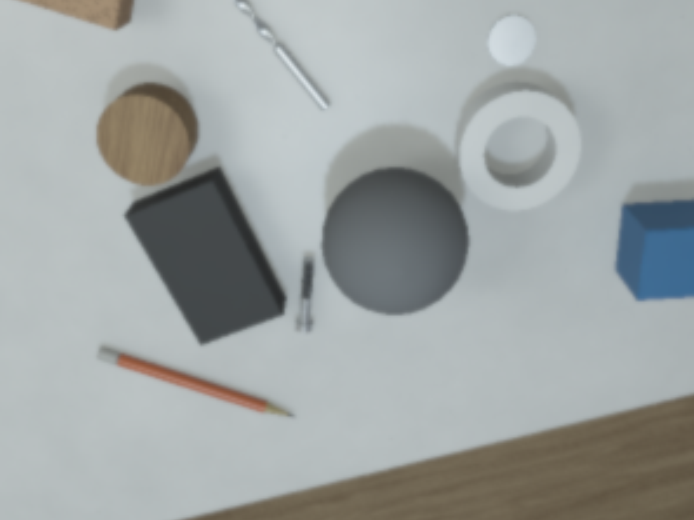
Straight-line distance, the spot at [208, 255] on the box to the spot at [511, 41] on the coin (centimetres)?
Between the spot at [208, 255] on the box and the spot at [511, 41] on the coin, the distance is 16.6 centimetres.
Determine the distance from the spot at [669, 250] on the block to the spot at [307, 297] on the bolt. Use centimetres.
The distance from the spot at [669, 250] on the block to the spot at [307, 297] on the bolt is 17.1 centimetres.
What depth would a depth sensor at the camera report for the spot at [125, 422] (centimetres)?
Relative to the camera, the spot at [125, 422] sits at a depth of 42.3 centimetres.
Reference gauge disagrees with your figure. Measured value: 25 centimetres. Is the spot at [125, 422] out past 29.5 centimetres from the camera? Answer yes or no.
no
